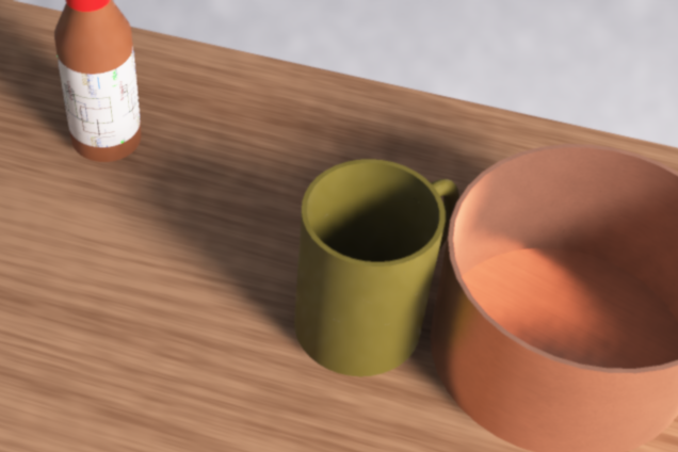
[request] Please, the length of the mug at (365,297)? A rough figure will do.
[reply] 5 in.
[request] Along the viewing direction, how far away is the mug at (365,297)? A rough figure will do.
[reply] 26 in.
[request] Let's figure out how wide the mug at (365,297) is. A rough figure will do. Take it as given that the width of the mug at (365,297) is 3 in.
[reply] 3 in.
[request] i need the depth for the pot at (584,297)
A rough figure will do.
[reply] 28 in.
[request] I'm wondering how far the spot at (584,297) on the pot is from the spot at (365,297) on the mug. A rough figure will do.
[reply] 7 in.
